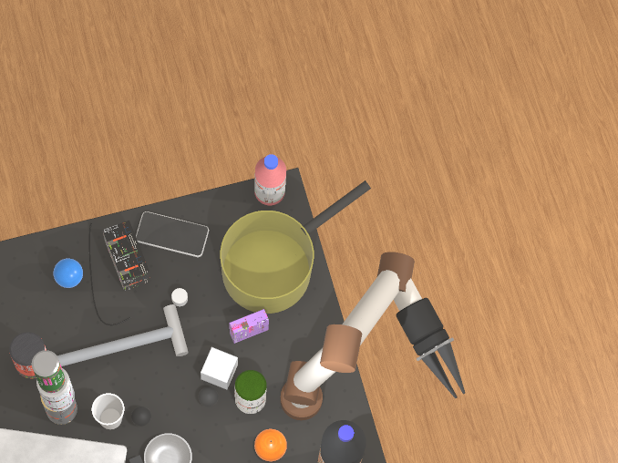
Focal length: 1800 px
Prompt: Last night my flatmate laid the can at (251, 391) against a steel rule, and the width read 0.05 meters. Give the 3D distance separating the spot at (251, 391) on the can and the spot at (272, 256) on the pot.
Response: ~0.29 meters.

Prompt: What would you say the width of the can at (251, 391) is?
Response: 0.05 meters.

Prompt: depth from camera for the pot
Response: ~3.17 meters.

